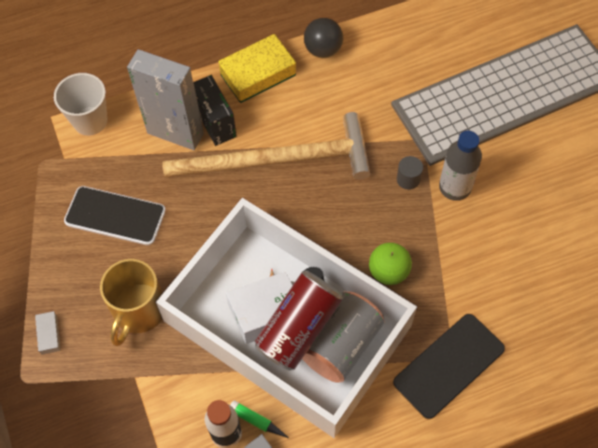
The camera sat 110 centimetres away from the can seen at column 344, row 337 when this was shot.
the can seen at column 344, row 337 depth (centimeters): 110
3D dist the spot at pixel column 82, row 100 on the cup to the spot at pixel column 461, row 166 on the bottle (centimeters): 55
